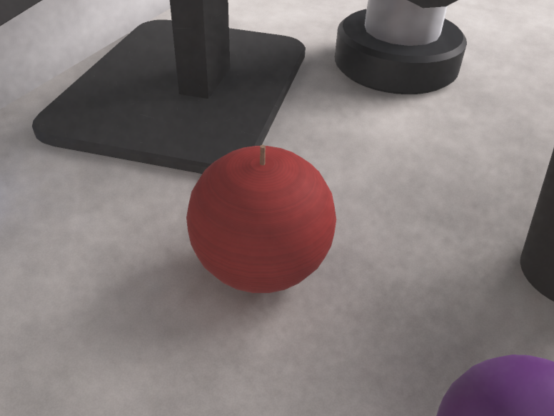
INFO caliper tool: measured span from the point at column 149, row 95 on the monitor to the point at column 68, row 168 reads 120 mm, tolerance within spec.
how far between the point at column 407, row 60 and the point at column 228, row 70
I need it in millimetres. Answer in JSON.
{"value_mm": 190}
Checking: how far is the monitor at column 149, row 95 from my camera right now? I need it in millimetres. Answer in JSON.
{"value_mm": 541}
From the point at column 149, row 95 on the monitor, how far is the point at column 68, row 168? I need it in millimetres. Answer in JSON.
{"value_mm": 120}
